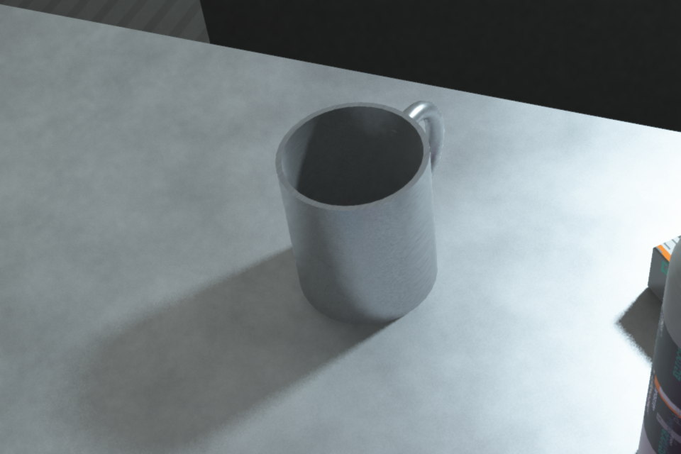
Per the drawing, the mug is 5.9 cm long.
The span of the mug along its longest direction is 5.9 cm.
